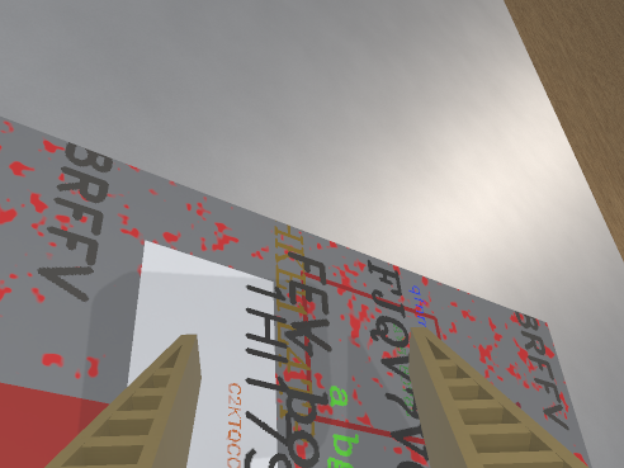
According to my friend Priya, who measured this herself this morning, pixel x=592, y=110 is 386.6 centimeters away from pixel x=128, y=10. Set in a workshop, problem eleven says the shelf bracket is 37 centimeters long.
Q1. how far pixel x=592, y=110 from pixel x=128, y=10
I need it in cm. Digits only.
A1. 386.6

